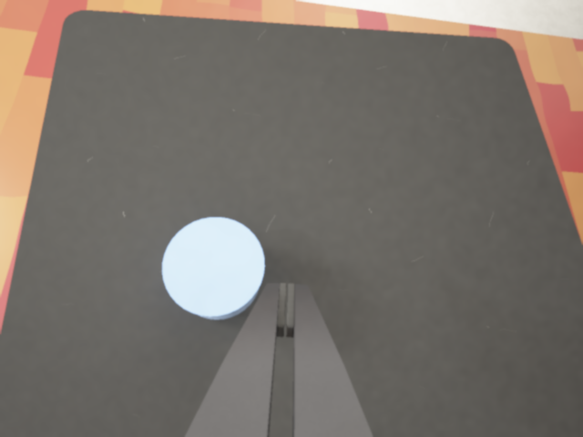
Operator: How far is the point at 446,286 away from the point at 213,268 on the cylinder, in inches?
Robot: Taking depth into account, the point at 213,268 on the cylinder and the point at 446,286 are 6.6 inches apart.
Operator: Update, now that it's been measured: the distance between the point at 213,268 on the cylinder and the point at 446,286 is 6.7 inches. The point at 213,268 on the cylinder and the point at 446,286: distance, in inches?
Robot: From the point at 213,268 on the cylinder to the point at 446,286 it is 6.7 inches.
